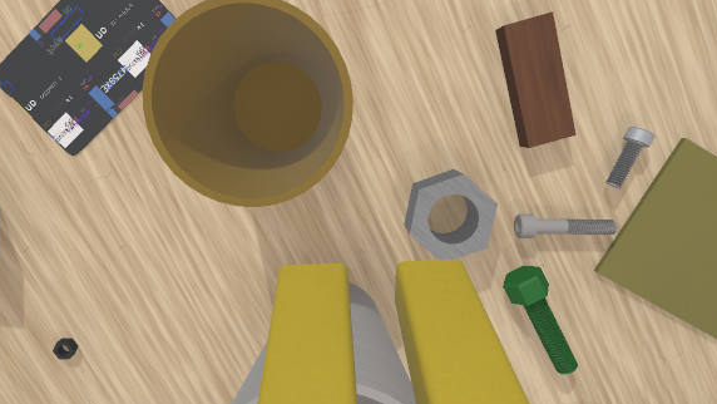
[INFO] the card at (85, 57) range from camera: 8.6 in
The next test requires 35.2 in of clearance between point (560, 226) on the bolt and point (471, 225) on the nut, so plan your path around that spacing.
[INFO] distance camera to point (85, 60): 8.6 in
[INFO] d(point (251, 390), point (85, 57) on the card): 7.1 in
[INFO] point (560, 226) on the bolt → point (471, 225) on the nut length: 1.8 in
